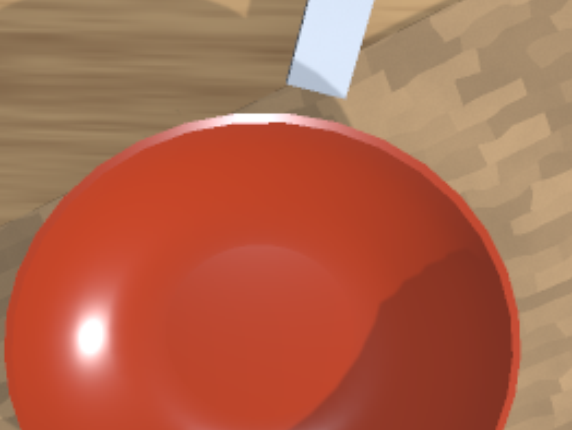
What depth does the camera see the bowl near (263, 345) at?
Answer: 28.1 cm.
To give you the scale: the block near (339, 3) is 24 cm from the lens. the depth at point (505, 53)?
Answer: 25.9 cm.
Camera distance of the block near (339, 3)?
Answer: 24 cm.
